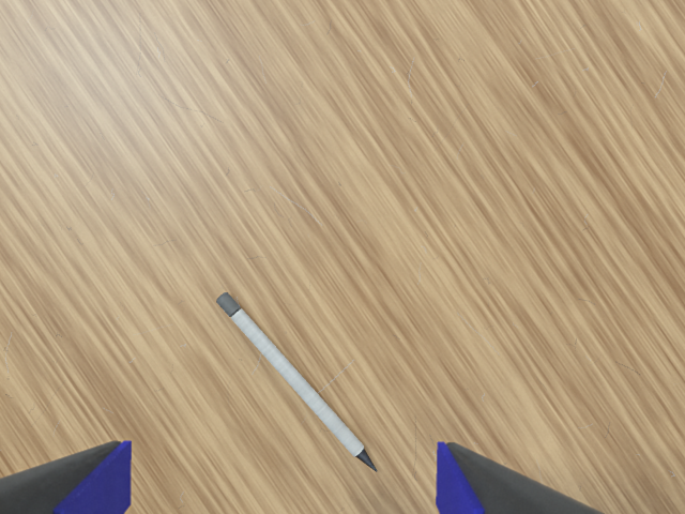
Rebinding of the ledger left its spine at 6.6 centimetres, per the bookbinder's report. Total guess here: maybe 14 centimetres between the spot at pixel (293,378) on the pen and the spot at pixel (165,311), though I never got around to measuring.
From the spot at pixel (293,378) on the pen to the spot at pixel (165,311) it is 7.4 centimetres.
